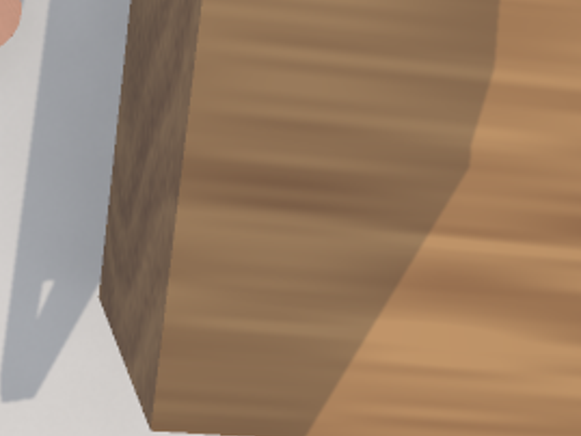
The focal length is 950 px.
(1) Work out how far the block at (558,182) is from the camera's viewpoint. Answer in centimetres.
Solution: Its depth is about 9.3 centimetres.
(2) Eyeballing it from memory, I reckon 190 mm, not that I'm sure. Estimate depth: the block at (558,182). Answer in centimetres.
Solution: Looks like 9.3 centimetres.
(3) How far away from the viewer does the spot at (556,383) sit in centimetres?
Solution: Looks like 9.7 centimetres.
